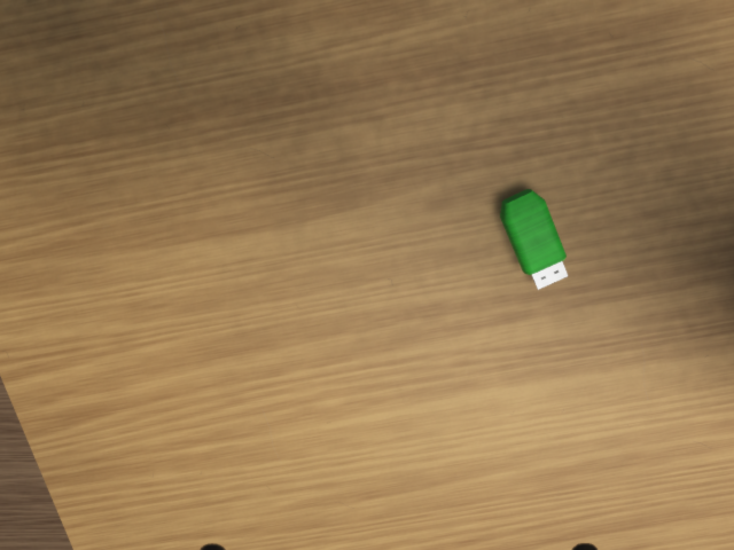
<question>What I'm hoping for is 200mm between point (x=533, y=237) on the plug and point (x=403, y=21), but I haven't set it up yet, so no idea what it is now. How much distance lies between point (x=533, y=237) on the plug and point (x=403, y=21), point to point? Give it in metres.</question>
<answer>about 0.105 metres</answer>
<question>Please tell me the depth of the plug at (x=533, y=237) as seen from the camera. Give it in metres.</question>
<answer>about 0.255 metres</answer>
